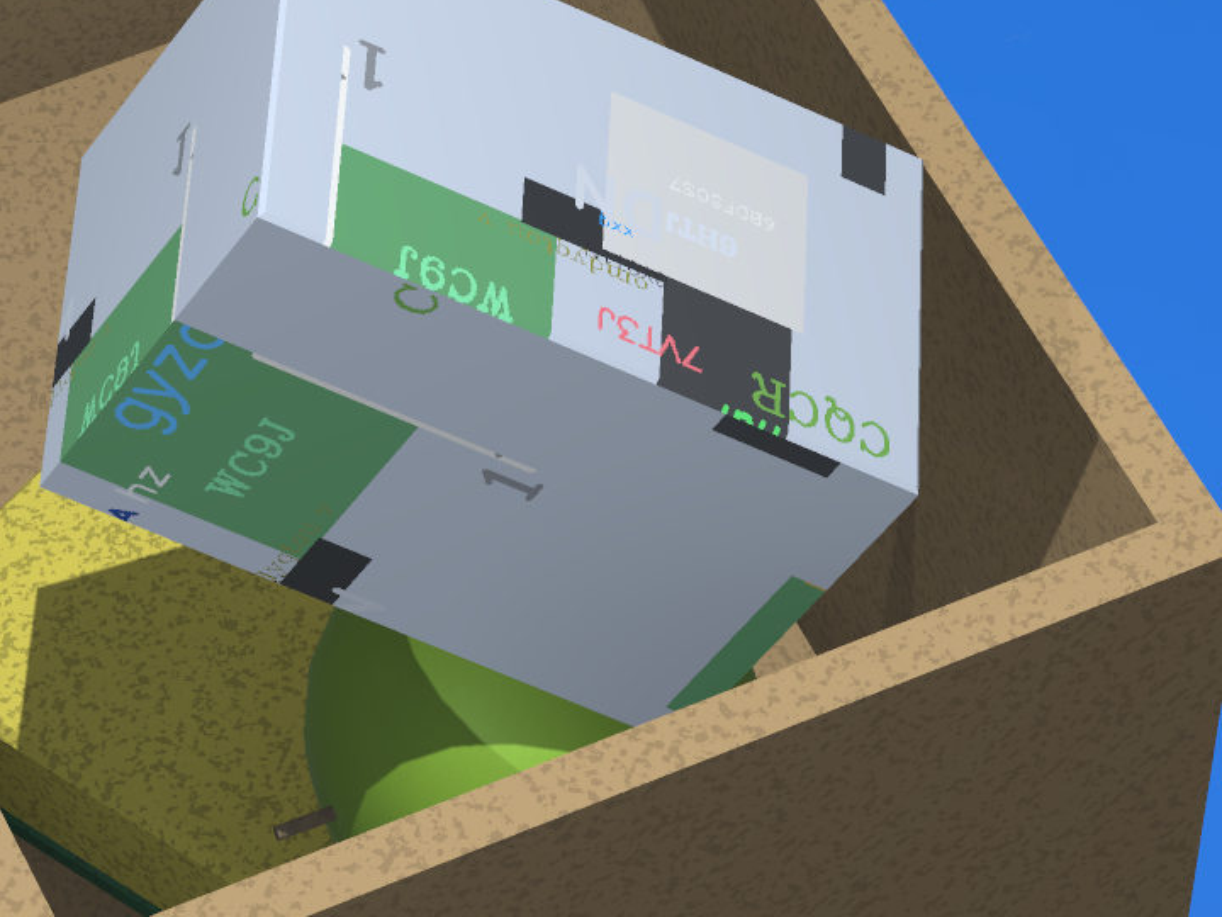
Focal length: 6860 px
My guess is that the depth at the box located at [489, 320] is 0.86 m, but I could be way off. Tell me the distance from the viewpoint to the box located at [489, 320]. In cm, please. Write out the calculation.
True span ≈ 9.9 cm
Endpoints: (378, 624), (620, 28)
Span in pixels = √((620 − 378)² + (624 − 28)²) = 643 px
Distance = focal length × true span / span in pixels = 6860 × 9.9 / 643 = 105.6 cm
